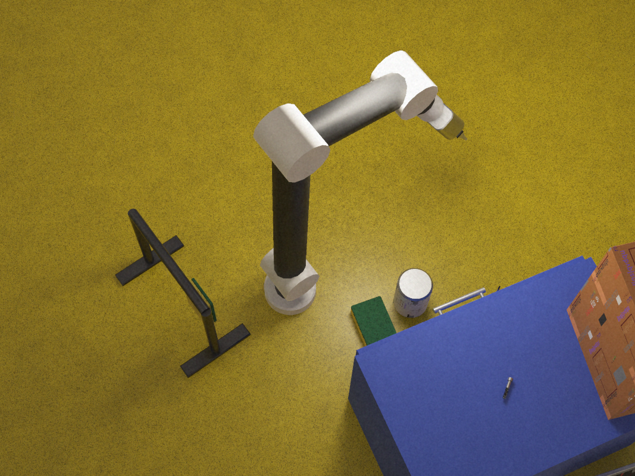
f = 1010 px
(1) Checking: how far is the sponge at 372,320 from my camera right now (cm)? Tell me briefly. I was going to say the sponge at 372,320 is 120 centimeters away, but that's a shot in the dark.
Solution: Roughly 214 centimeters from the viewpoint.
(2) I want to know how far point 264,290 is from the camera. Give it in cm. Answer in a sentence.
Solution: It's 216 centimeters away.
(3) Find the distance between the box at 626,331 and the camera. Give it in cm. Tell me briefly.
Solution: 162 centimeters from the camera.
